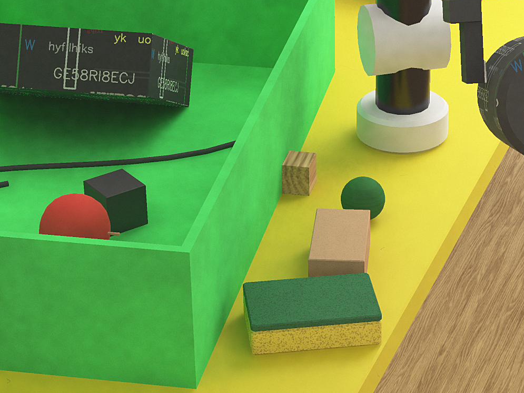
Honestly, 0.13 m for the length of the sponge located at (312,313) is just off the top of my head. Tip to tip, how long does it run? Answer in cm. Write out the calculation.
Distance ~ 137.4 cm
Edges: (245, 319), (379, 307)
Span in the image = sqrt((379 - 245)**2 + (319 - 307)**2) = 135 px
Focal length ~ 1750 px
Real span = distance * span in the image / focal length = 137.4 * 135 / 1750 = 10.6 cm
